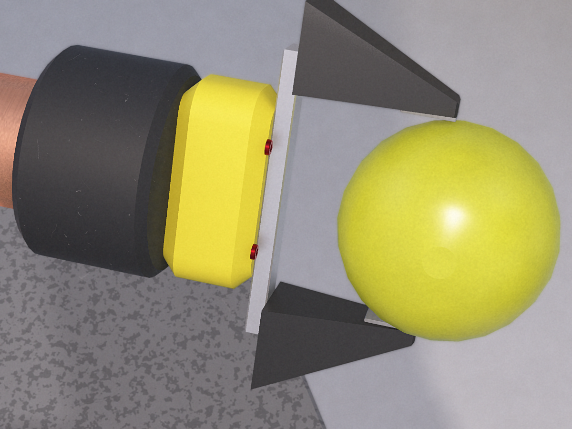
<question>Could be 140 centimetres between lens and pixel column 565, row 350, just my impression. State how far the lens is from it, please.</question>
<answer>152.5 centimetres</answer>
